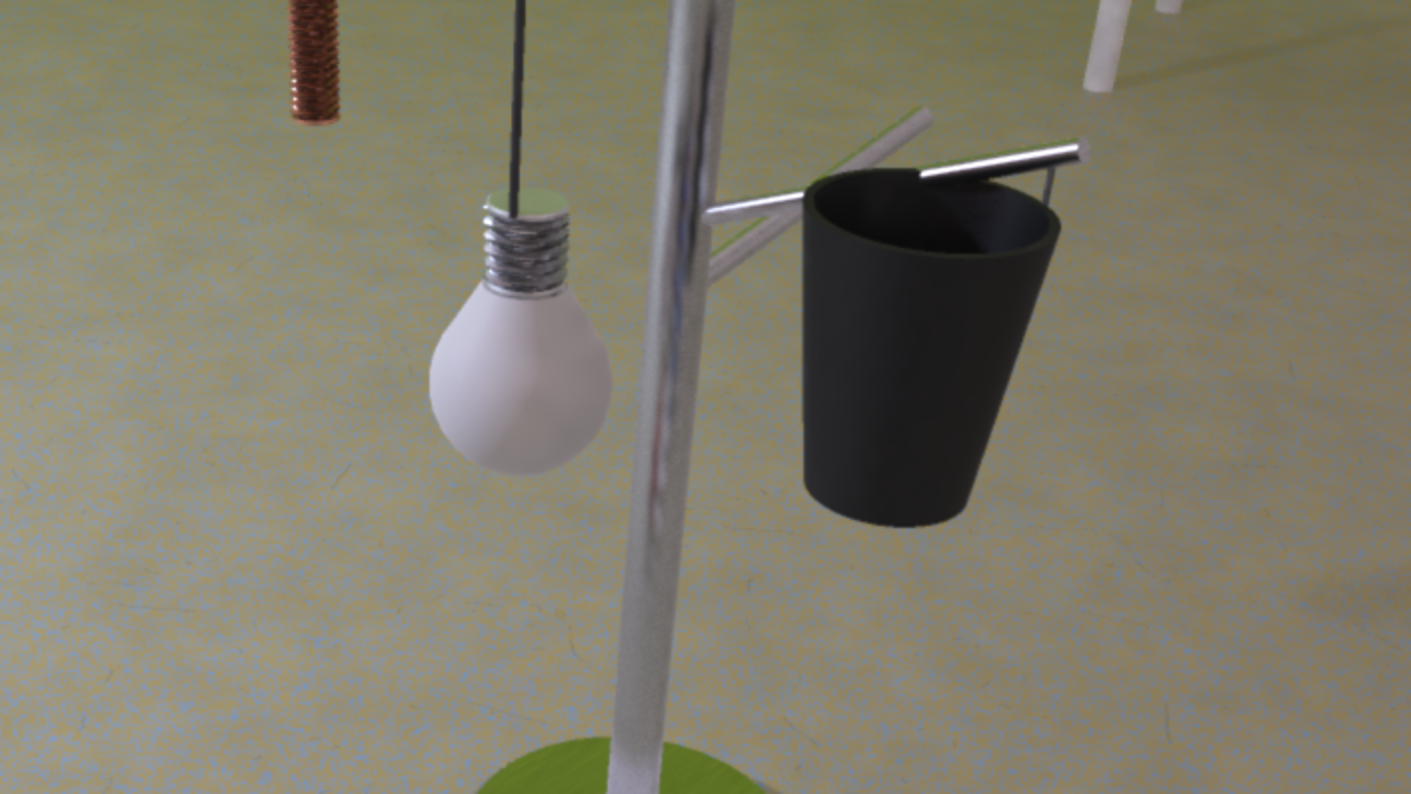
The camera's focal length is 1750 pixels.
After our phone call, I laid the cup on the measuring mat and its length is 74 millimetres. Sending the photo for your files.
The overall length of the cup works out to 74 millimetres.
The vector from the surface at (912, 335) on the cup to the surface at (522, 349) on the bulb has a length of 89 millimetres.
